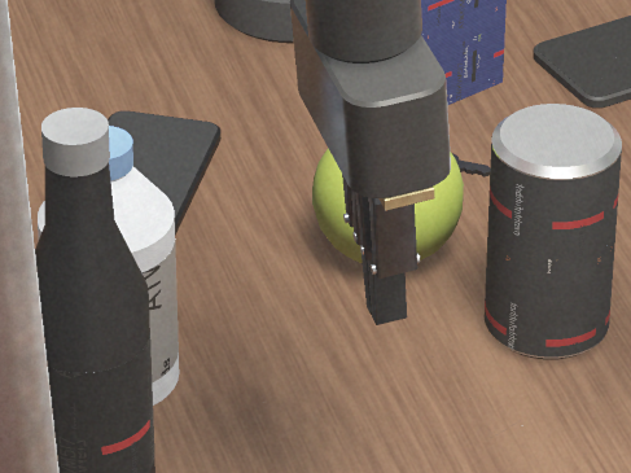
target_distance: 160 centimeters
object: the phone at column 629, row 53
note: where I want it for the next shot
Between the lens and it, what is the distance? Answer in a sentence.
It's 176 centimeters away.

